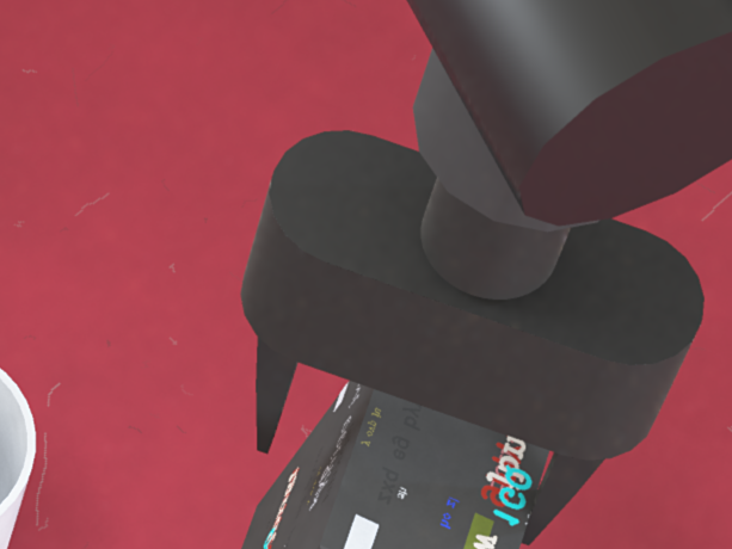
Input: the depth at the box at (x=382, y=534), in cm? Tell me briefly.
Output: The depth is 121.6 centimetres.
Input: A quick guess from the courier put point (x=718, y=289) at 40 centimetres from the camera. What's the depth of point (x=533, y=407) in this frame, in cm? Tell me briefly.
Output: It's 115.3 centimetres away.
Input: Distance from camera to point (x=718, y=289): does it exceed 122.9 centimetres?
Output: yes
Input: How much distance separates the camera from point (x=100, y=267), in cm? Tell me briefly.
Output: The camera is 159.2 centimetres from point (x=100, y=267).
